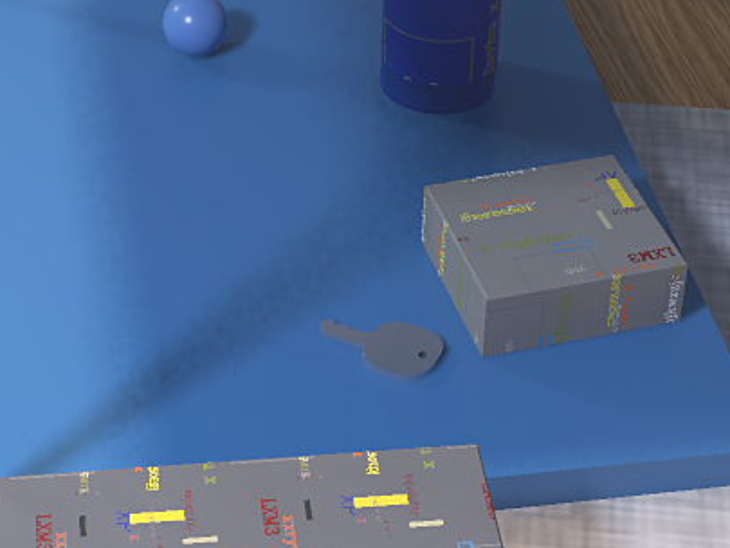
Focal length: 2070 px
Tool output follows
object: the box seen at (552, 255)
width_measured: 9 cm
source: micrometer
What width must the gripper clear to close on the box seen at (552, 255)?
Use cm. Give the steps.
Physical span: about 9.0 cm (from the question)
There's nothing to calculate: the width is 9.0 cm.
